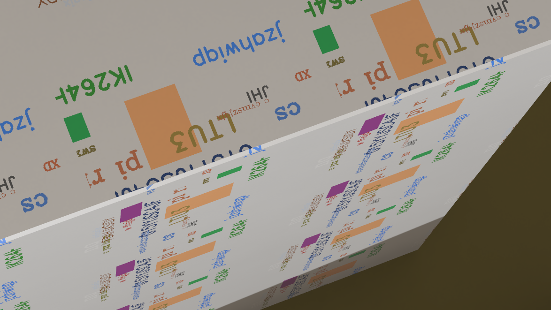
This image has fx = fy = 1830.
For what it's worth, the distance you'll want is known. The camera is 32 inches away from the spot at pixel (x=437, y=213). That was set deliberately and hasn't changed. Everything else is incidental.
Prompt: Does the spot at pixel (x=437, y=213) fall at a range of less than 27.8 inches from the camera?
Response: No

